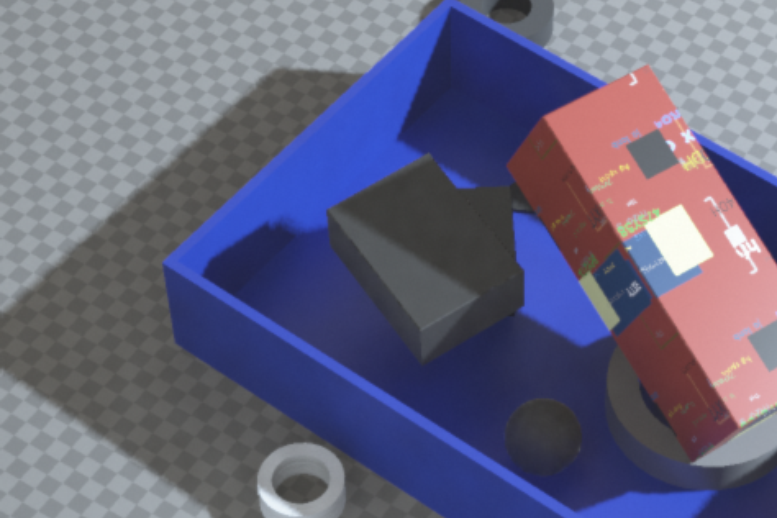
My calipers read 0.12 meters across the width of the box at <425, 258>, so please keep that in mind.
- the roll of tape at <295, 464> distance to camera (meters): 1.56
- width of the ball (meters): 0.05
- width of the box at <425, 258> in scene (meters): 0.12
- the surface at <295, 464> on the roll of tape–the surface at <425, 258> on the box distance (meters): 0.16
